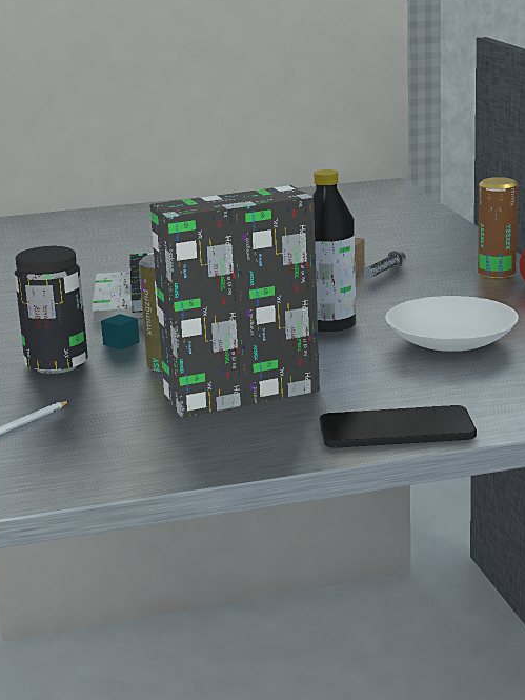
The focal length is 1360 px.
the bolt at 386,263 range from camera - 6.3 feet.
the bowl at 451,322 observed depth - 5.6 feet.
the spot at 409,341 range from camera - 5.3 feet.
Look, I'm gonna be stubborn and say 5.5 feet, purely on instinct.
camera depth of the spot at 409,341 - 5.3 feet.
